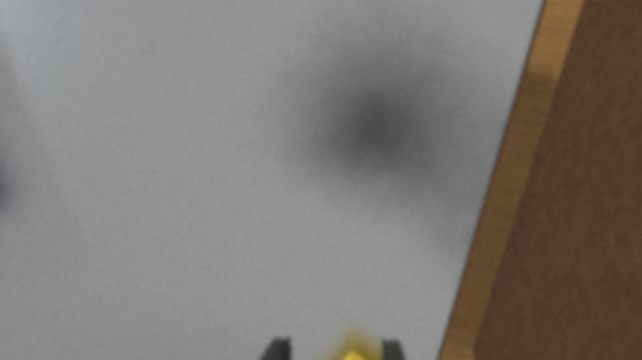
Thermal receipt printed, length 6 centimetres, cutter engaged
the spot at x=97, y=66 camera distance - 20 centimetres
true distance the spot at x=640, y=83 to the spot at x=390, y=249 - 57 centimetres
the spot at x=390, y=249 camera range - 21 centimetres
